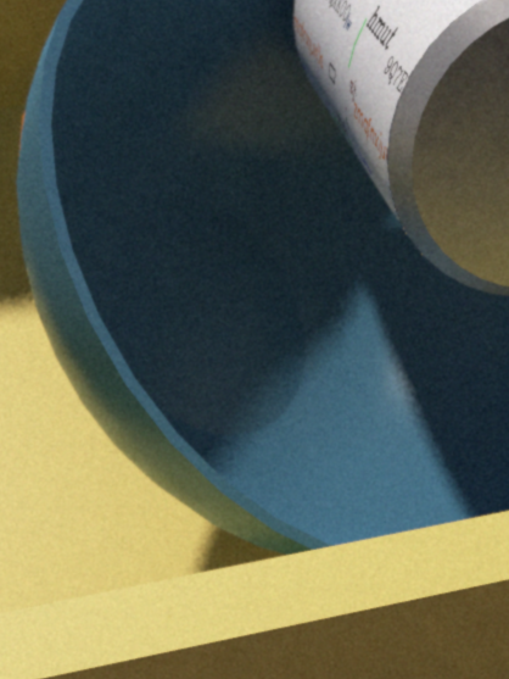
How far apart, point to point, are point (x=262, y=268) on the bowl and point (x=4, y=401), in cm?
10 cm
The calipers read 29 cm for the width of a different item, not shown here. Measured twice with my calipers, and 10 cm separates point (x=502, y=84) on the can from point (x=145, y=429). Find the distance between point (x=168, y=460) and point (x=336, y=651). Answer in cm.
6 cm
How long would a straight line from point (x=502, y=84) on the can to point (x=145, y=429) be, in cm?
10 cm
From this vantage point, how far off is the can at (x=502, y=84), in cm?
29 cm
